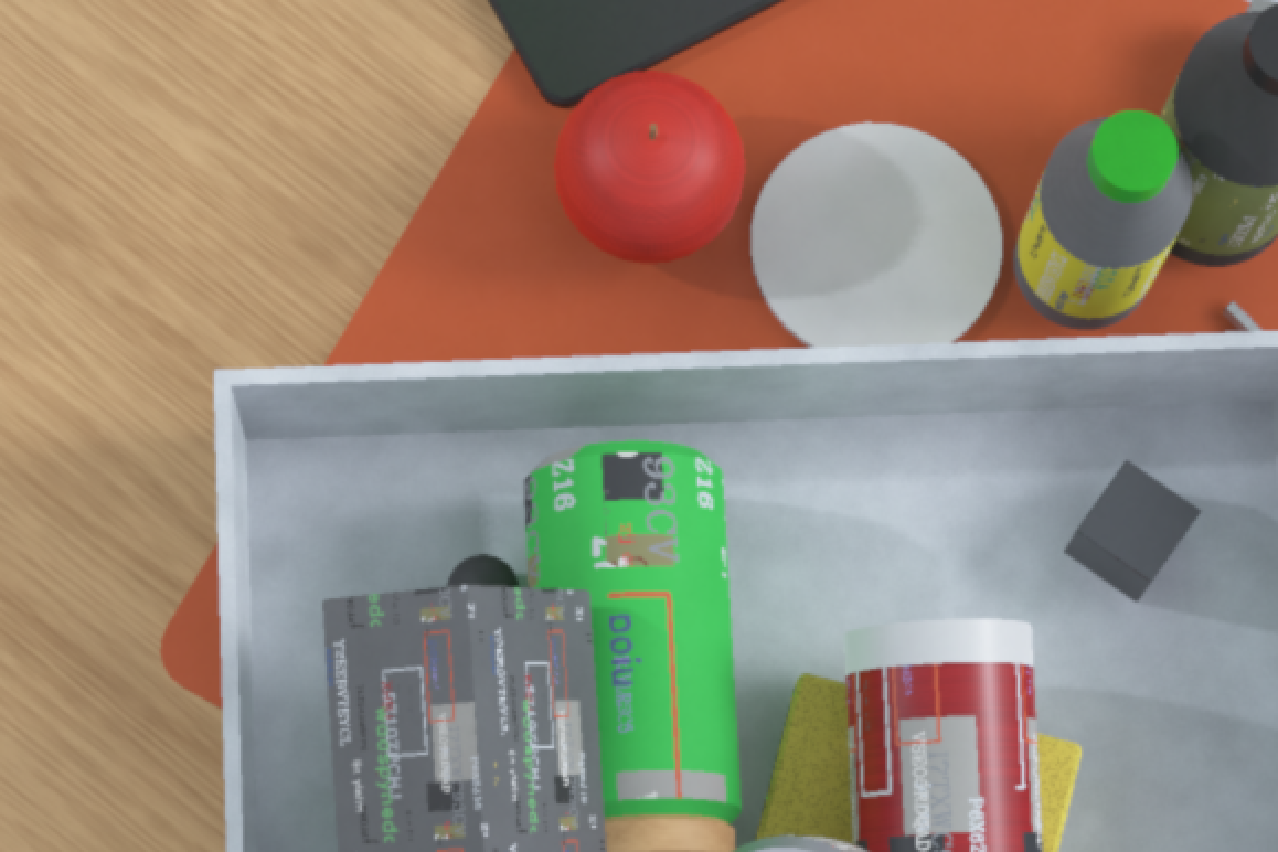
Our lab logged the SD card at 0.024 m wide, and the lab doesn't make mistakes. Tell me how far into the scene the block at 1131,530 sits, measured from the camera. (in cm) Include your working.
True span ≈ 3.2 cm
Opposite edges: (1095, 506), (1168, 556)
Span in pixels = √((1168 − 1095)² + (556 − 506)²) = 88 px
Focal length ≈ 3670 px
Distance = focal length × true span ÷ span in pixels = 3670 × 3.2 ÷ 88 = 133.5 cm
